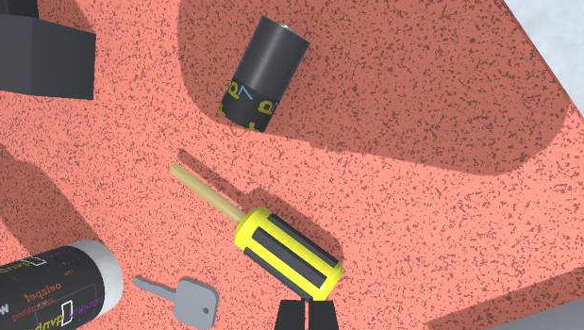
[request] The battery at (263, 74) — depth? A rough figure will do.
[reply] 19 cm
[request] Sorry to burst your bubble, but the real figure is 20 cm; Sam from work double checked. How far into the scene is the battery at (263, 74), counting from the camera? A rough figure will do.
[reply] 20 cm
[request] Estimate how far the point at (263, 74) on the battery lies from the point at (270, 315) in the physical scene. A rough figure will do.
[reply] 14 cm
